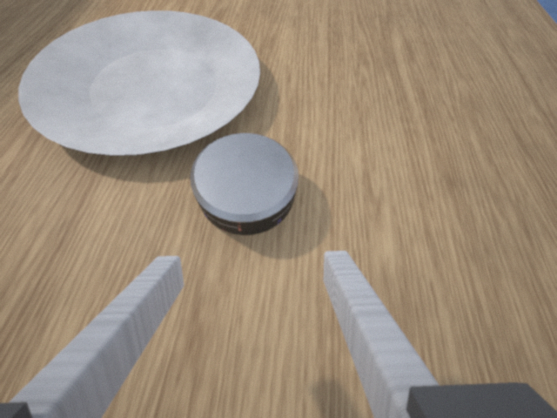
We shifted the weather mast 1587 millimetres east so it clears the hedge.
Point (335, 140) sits 253 millimetres from the camera.
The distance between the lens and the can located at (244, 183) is 180 millimetres.
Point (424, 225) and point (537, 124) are 223 millimetres apart.
